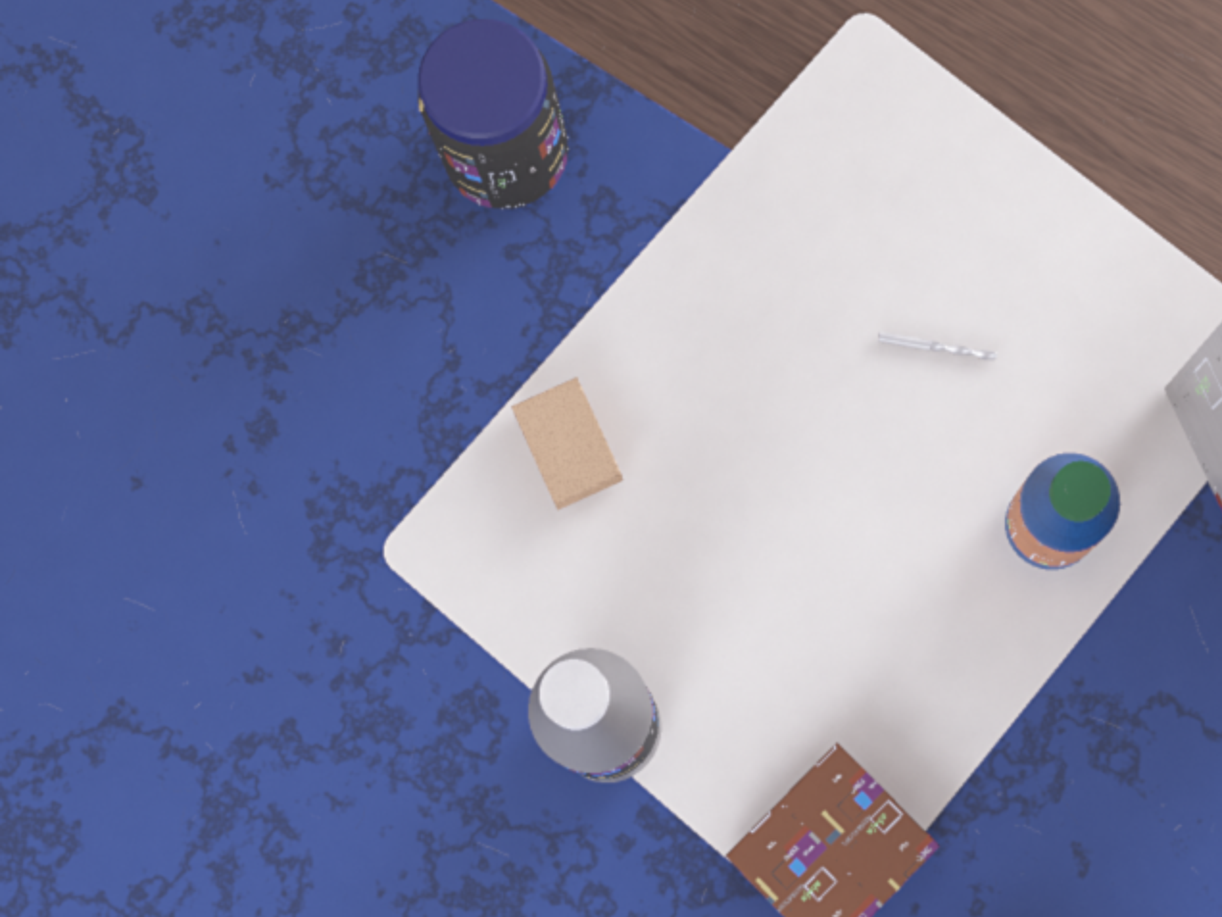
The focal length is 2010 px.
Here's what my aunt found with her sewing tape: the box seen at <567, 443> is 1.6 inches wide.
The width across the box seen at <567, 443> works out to 1.6 inches.
